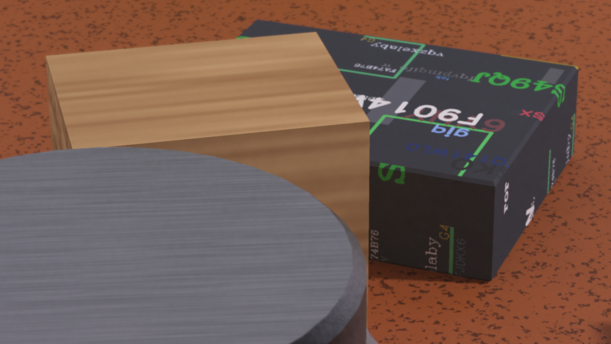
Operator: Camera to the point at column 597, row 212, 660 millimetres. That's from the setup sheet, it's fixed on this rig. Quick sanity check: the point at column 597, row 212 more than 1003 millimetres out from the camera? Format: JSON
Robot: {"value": false}
